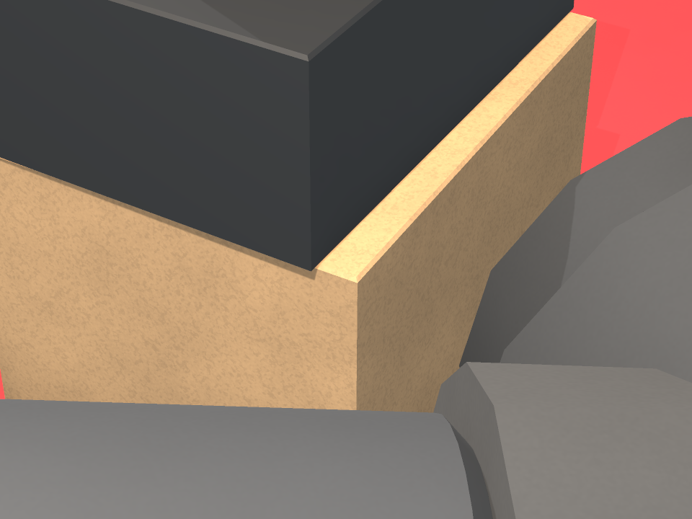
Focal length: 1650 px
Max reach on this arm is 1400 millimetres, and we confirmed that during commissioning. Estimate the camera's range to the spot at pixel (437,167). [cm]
38.9 centimetres
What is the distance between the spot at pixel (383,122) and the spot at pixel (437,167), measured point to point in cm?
2.9 centimetres
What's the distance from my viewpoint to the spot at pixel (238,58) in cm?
33.3 centimetres
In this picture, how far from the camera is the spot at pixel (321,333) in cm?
36.9 centimetres
